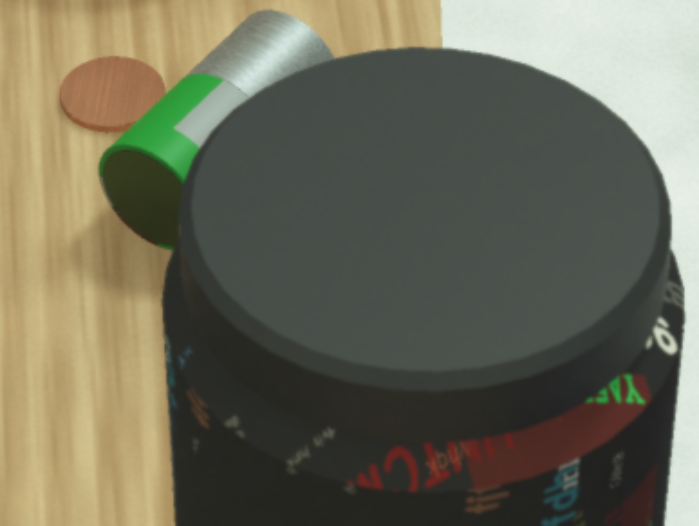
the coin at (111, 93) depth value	26 inches
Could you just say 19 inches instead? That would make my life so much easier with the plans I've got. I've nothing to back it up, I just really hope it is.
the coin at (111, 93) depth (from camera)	26 inches
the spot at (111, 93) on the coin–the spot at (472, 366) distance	9 inches
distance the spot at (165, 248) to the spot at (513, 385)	8 inches
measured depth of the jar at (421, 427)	18 inches
